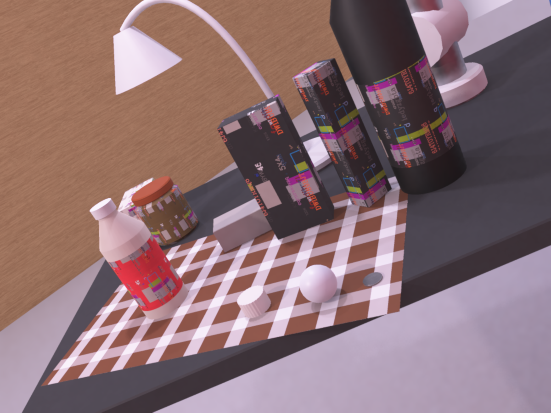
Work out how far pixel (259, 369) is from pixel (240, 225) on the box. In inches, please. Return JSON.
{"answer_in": 51.9}
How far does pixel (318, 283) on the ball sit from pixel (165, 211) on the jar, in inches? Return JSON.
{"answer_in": 16.9}
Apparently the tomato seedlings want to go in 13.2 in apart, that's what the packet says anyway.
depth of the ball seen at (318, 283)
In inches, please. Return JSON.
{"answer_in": 21.4}
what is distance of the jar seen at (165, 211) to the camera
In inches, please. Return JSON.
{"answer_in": 35.4}
